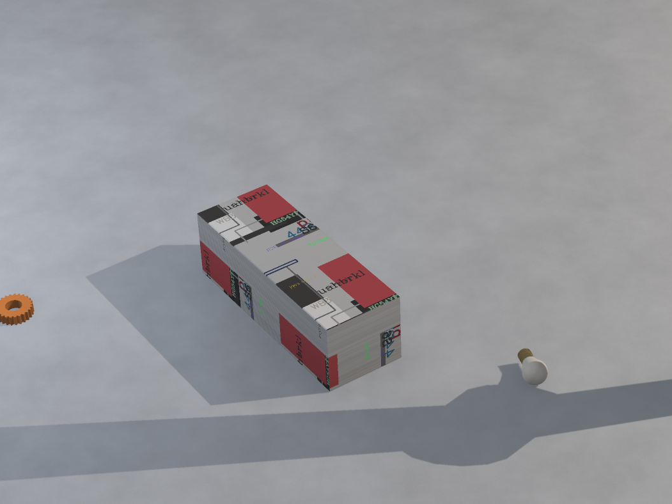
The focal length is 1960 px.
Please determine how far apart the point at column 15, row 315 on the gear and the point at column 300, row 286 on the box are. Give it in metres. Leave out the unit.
0.26

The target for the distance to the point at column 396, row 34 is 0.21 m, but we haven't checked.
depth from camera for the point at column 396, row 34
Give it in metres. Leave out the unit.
2.08

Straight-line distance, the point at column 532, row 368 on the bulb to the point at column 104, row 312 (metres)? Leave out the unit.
0.38

